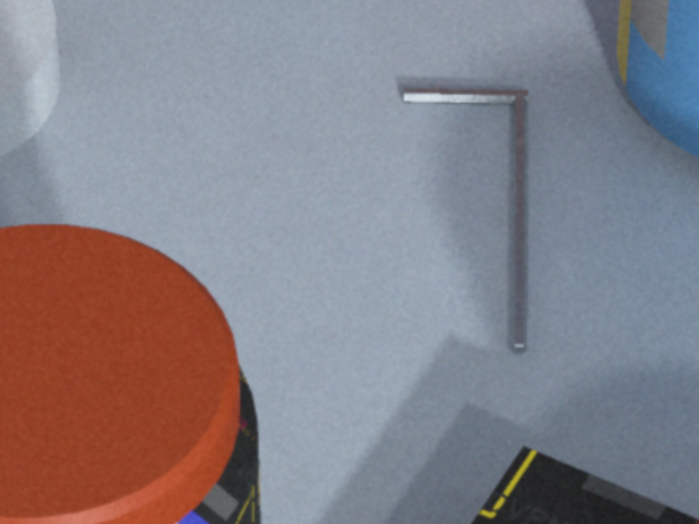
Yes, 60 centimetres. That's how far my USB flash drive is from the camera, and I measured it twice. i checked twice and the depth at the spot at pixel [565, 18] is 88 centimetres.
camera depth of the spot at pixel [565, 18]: 88 centimetres
